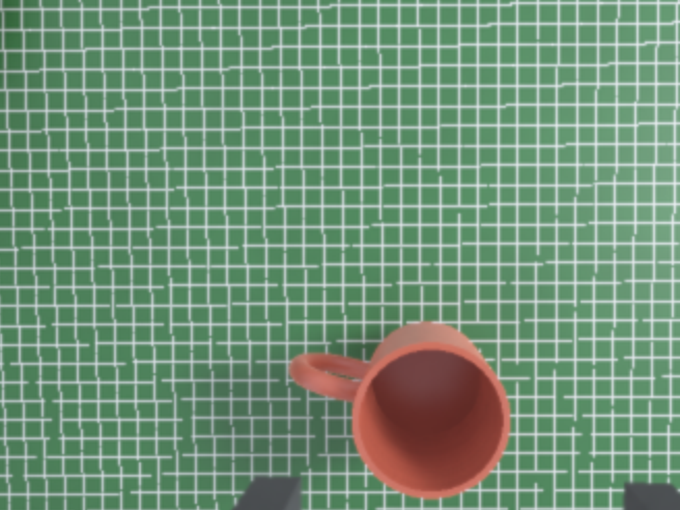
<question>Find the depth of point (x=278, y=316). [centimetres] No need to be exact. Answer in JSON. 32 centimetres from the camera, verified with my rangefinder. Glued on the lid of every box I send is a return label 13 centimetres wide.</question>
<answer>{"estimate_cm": 32}</answer>
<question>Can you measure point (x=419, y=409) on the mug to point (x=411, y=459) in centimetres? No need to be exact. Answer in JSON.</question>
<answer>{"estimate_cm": 5}</answer>
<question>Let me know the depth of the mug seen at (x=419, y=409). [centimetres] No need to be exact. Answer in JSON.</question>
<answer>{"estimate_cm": 30}</answer>
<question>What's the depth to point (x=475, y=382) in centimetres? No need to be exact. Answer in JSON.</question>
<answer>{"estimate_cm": 30}</answer>
